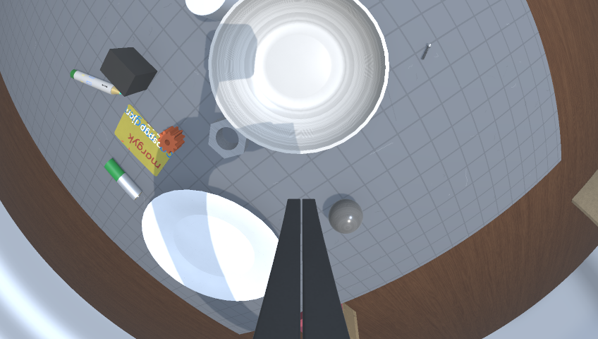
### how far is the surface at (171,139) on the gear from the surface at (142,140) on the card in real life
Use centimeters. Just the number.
6.2

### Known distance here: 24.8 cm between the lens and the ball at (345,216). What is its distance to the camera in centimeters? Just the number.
24.8

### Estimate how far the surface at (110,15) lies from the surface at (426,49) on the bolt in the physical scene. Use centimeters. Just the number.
35.9

